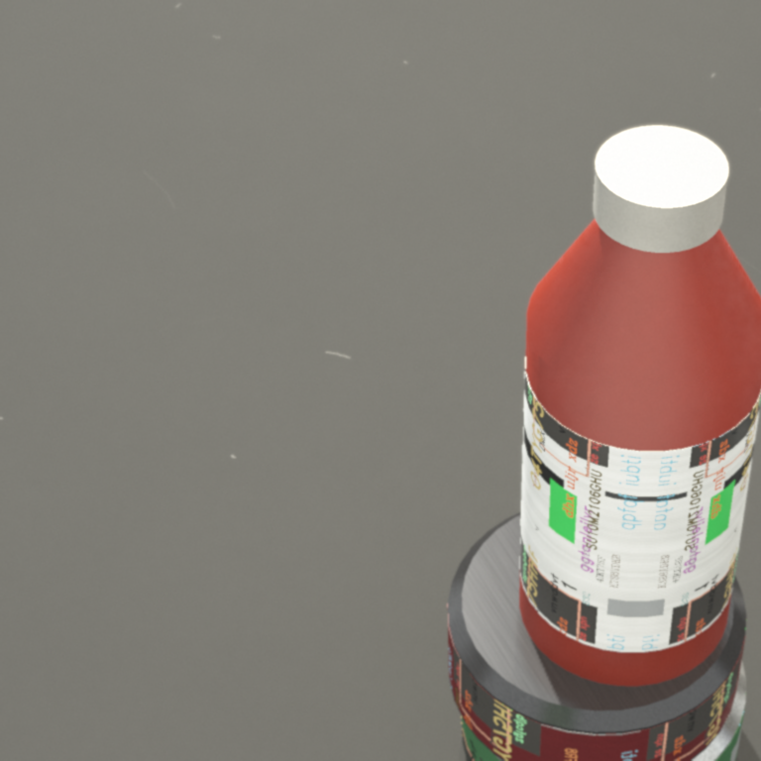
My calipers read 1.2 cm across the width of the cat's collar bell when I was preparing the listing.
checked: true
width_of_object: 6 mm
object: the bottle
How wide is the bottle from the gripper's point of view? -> I think there's been a mix-up: it looks like 6 cm, not 6 mm.
